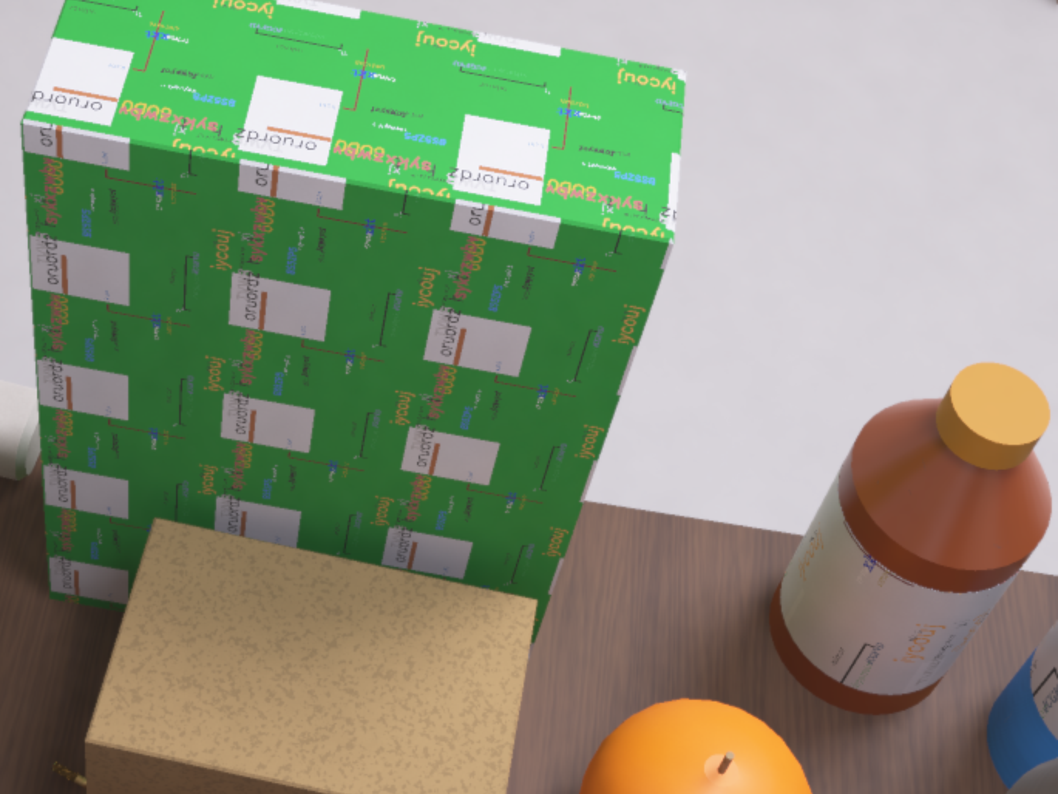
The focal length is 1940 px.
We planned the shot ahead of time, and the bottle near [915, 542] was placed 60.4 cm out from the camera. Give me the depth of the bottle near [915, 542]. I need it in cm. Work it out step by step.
Depth = 60.4 cm (from the question)
Answer: 60.4 cm
